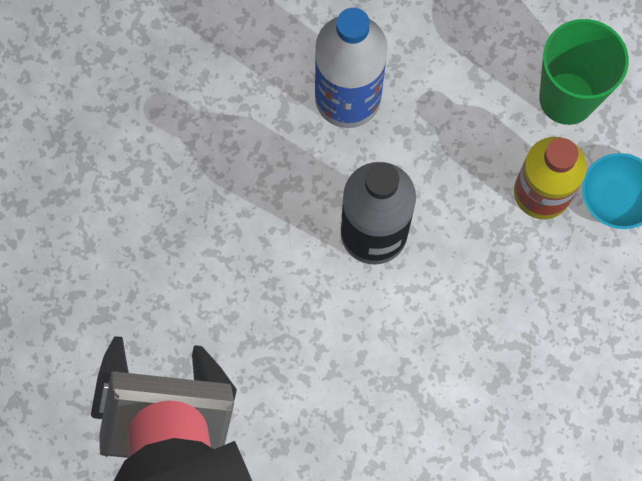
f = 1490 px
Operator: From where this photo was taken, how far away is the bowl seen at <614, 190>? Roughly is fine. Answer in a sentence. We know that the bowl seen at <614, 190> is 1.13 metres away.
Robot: The stated value is 1.13 metres.
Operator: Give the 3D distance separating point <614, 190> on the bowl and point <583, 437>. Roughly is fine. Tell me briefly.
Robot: 0.19 metres
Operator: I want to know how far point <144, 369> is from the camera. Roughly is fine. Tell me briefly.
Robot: Depth: 1.09 metres.
